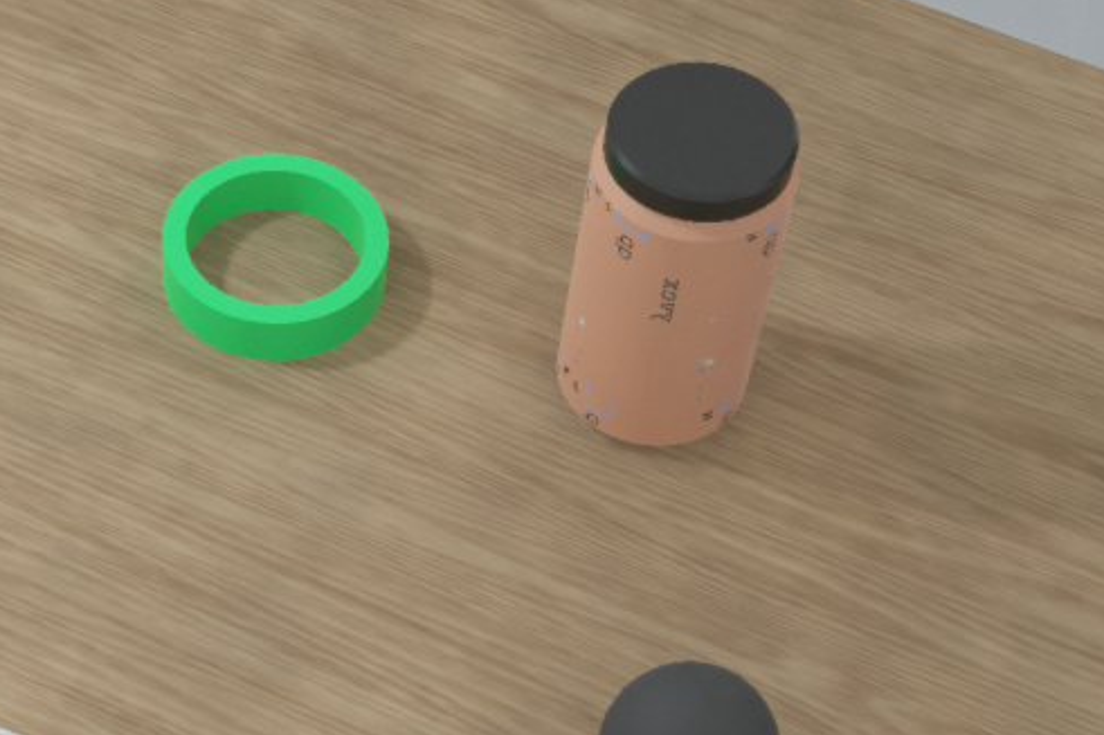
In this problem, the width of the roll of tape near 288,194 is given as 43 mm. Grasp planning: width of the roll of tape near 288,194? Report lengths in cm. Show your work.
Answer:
Physical size ≈ 4.3 cm (as stated)
Answer: 4.3 cm
